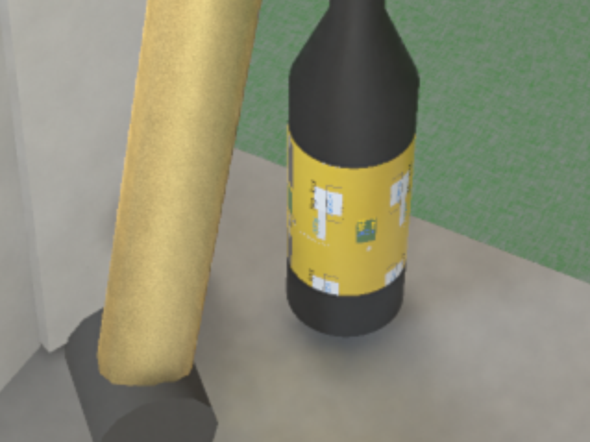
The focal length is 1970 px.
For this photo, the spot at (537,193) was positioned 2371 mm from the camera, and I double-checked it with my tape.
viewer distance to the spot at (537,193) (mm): 2371
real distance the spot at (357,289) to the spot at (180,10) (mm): 405
